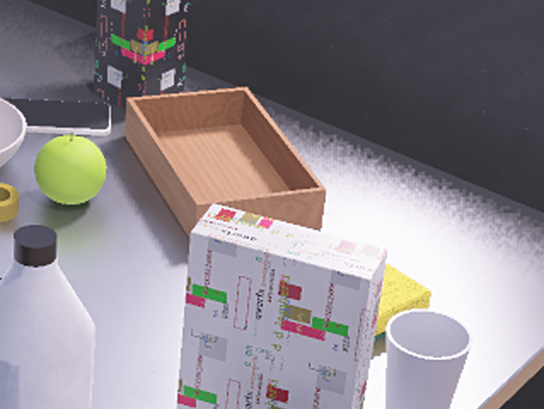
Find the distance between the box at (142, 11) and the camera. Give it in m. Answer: Around 1.96 m.
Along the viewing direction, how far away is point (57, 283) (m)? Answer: Around 1.22 m.
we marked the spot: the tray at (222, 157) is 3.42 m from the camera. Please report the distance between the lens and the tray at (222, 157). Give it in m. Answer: 3.42 m.
